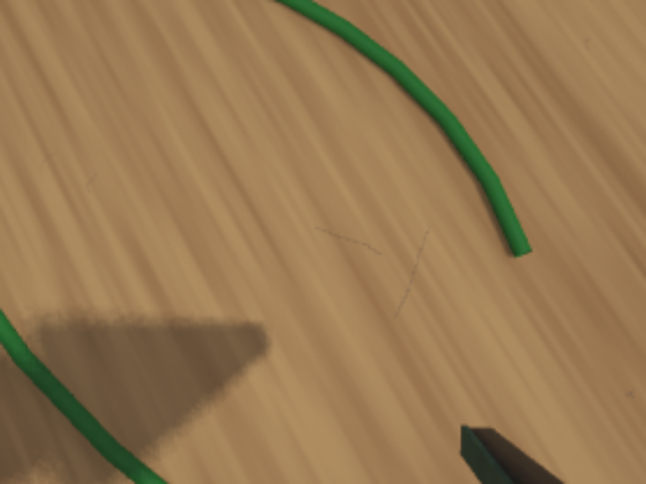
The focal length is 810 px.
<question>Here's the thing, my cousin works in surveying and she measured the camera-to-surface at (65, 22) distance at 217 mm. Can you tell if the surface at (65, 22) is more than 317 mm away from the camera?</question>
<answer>no</answer>
